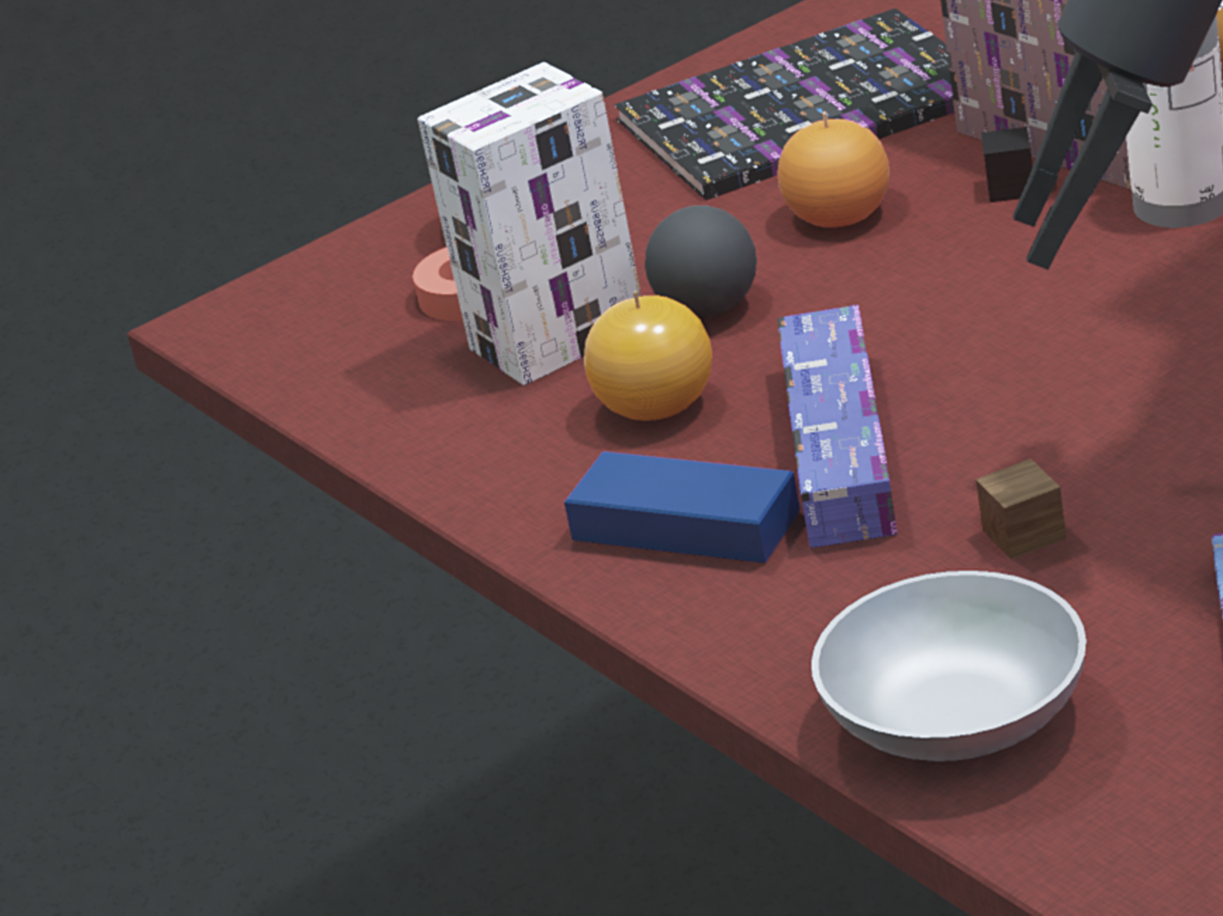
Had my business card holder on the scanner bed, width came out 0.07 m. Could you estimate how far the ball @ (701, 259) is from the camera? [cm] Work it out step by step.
Real size ≈ 6.5 cm
Endpoints: (652, 233), (751, 284)
Size in the image = √((751 - 652)² + (284 - 233)²) = 111 px
Focal length ≈ 3170 px
Distance from the camera = focal length · real size / size in the image = 3170 · 6.5 / 111 = 185.6 cm
